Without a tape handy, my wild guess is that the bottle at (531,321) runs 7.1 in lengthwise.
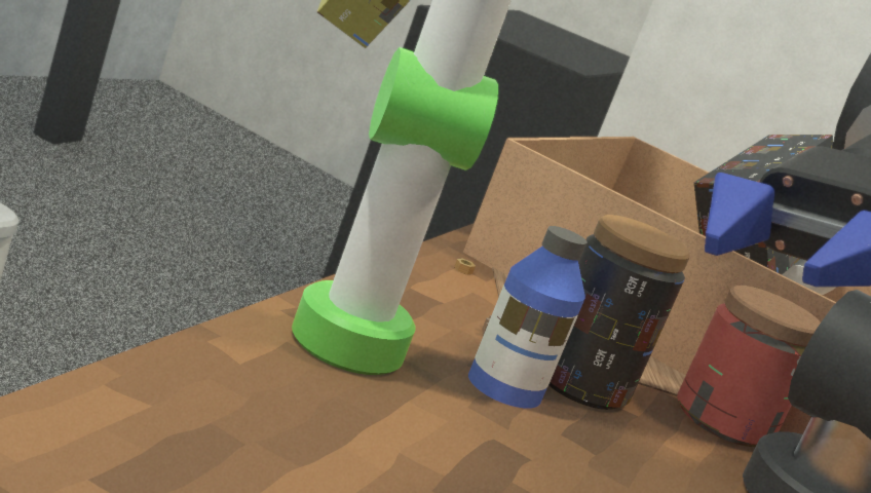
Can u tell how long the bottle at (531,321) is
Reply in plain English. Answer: Looks like 5.3 in.
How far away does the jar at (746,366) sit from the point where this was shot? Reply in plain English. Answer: Roughly 38.3 in from the viewpoint.
